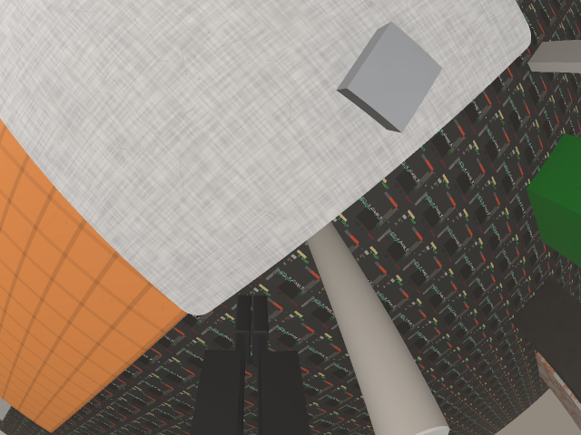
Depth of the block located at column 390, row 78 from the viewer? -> Approximately 0.119 m
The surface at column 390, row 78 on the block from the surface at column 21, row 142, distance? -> Approximately 0.203 m
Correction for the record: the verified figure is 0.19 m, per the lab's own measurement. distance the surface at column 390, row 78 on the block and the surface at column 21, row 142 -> 0.19 m
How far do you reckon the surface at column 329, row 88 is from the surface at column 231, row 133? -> Approximately 0.049 m
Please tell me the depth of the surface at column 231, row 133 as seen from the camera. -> Approximately 0.127 m
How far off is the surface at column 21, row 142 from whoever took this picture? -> Approximately 0.109 m
